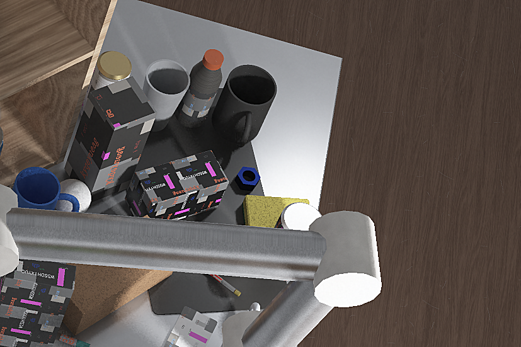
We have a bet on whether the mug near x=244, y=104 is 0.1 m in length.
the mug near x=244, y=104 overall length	0.12 m
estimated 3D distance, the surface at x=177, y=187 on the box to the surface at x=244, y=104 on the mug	0.18 m
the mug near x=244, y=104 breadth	0.08 m
